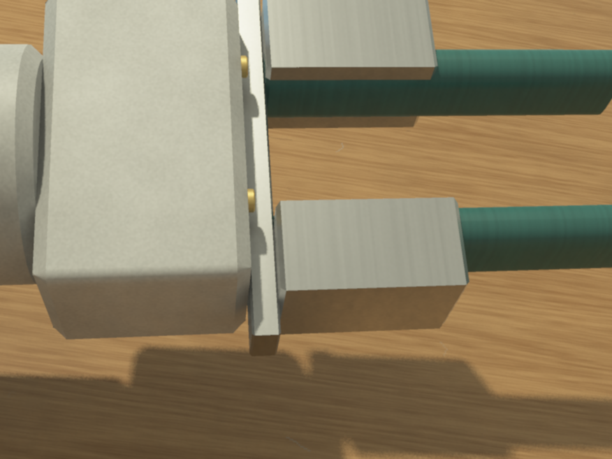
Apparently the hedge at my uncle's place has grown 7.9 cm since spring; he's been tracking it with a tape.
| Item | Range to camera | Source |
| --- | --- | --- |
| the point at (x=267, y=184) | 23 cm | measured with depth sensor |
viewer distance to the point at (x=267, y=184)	23 cm
